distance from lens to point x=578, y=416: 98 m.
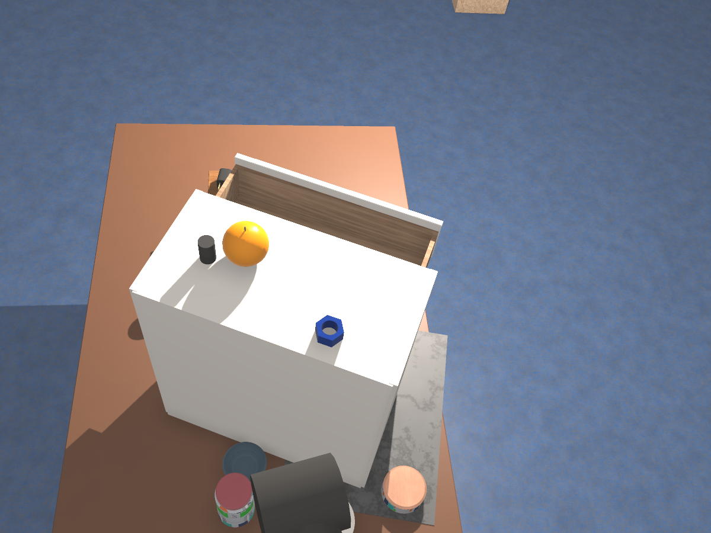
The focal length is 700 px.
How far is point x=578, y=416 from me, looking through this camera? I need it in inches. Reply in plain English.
I think there's been a mix-up: it looks like 98.4 inches, not 98 m.
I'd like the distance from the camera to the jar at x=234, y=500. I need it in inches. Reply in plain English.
Estimated at 48.5 inches.
